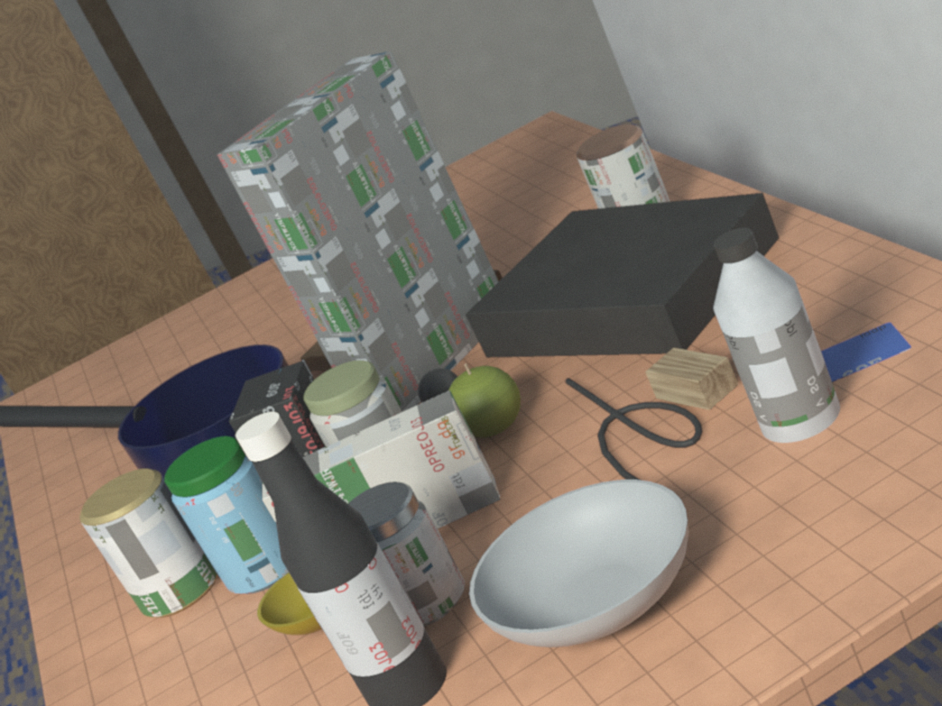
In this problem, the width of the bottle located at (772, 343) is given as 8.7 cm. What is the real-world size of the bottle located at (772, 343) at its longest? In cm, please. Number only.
23.4

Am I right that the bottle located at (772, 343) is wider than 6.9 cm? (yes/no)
yes

